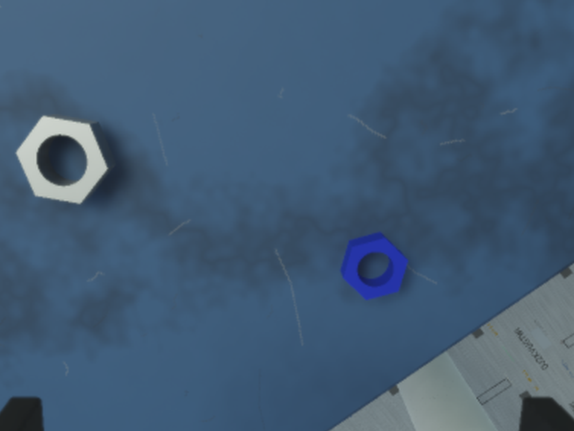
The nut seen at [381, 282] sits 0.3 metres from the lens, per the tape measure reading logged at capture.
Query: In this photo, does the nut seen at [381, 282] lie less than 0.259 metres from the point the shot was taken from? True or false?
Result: false
